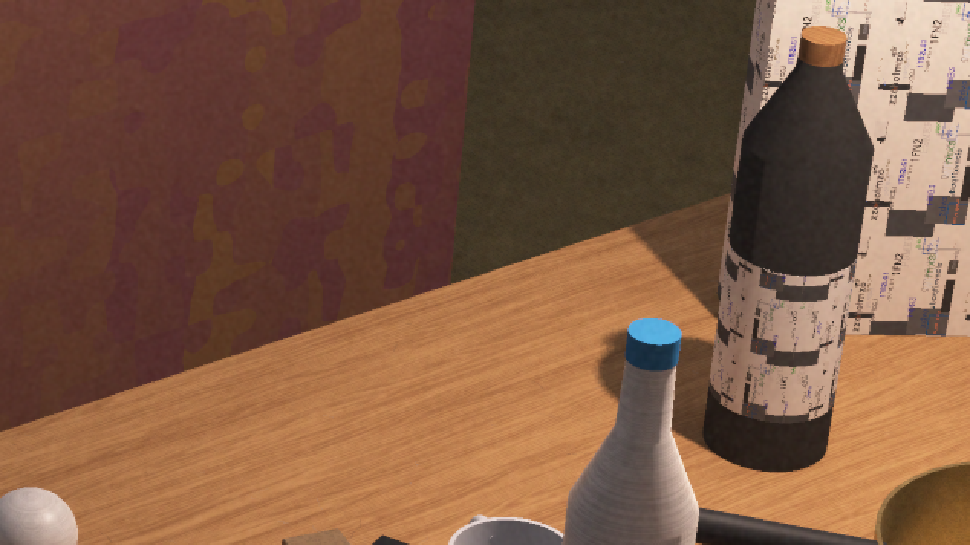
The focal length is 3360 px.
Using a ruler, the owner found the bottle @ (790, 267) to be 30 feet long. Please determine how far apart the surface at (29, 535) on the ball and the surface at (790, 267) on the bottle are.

1.8 feet.

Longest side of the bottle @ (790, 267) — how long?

That 30 feet doesn't fit this picture. I'd estimate 1 foot.

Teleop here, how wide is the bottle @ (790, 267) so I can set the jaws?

0.3 feet.

